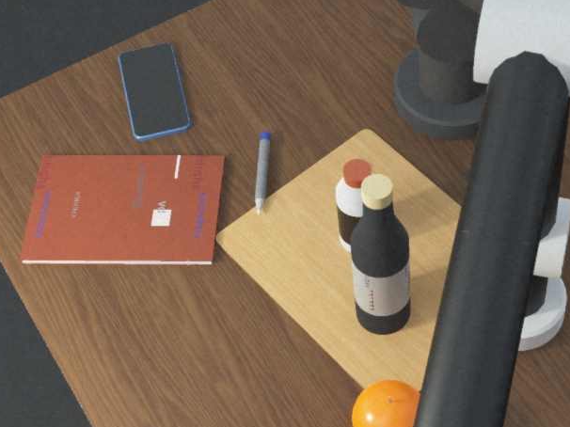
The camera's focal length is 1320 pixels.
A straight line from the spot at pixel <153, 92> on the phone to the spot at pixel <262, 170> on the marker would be 0.19m long.
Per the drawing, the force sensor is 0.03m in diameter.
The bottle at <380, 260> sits 1.32m from the camera.
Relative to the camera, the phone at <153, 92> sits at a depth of 1.65m.
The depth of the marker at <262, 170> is 1.56m.
